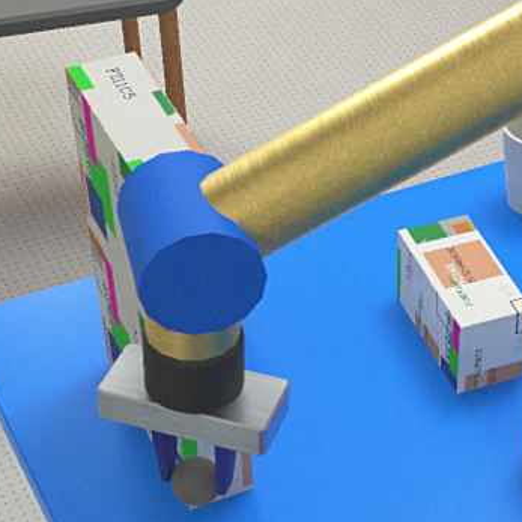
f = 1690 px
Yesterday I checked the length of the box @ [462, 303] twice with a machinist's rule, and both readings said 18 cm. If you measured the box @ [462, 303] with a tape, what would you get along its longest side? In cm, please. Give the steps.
True size = 18.0 cm (as stated)
There's nothing to calculate: the length is 18.0 cm.
